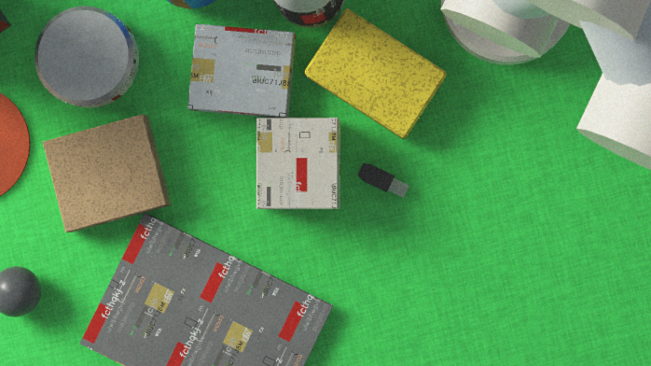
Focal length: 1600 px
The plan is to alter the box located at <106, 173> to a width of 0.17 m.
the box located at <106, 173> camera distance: 1.35 m
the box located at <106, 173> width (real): 0.09 m
